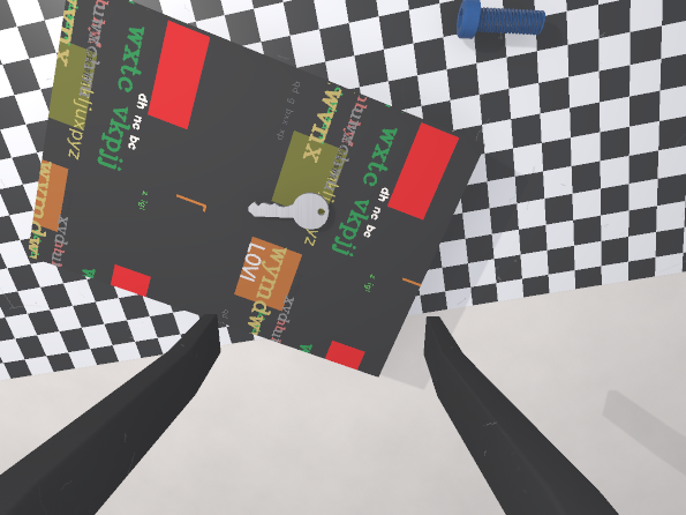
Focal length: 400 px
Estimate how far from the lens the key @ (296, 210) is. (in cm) 21.6
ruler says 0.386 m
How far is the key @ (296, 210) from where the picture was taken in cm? 38.6
